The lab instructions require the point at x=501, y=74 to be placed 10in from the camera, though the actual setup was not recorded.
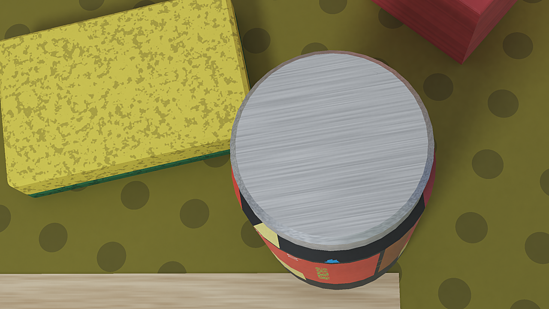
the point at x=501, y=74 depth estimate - 12.6in
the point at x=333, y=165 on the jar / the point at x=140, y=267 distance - 5.7in
